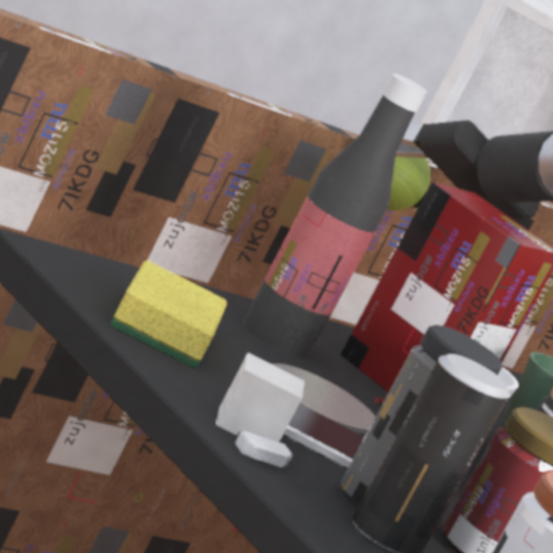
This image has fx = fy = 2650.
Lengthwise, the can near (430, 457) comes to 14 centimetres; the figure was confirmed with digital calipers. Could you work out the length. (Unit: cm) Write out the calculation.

True size: about 14.0 cm, as given
Answer: 14.0 cm
